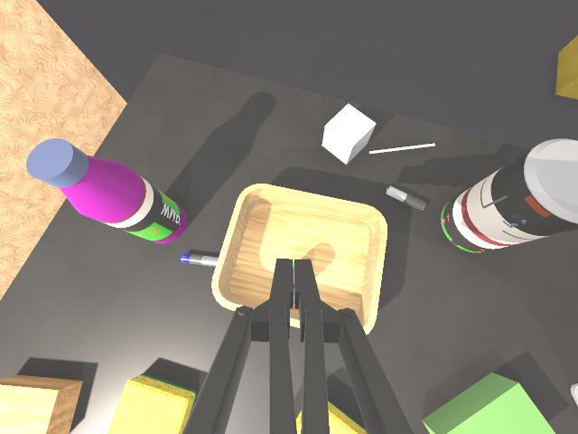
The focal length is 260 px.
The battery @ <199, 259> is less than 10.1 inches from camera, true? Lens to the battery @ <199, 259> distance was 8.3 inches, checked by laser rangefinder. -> yes
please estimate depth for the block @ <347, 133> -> 8.5 inches
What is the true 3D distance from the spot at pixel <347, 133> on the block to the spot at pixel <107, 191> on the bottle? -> 6.9 inches
